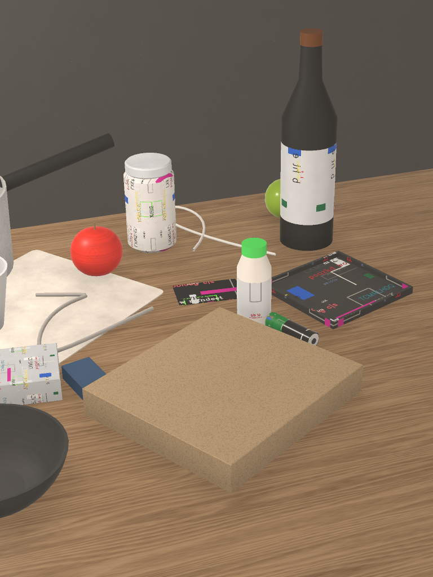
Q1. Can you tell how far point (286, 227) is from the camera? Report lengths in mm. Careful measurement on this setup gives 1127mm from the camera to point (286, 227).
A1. 1127mm

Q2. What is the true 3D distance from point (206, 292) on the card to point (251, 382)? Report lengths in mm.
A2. 213mm

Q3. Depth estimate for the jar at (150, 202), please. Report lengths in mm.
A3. 1095mm

